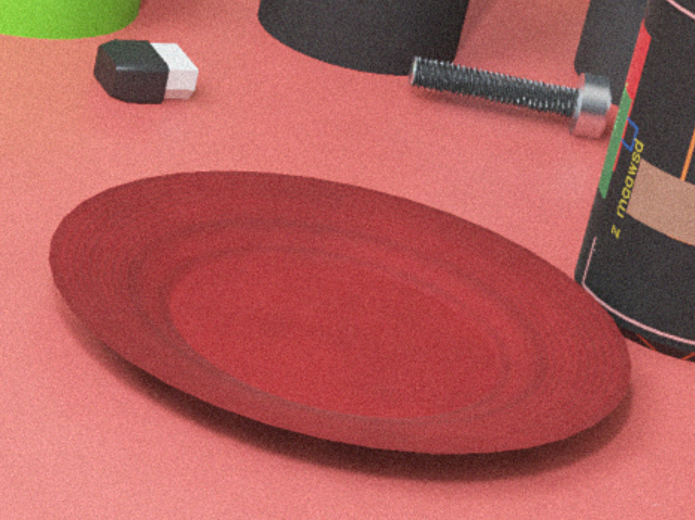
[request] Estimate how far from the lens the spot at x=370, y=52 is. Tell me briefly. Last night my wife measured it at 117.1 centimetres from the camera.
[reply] You said it's 117.1 centimetres.
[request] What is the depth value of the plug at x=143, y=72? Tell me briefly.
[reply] The camera is 109.2 centimetres from the plug at x=143, y=72.
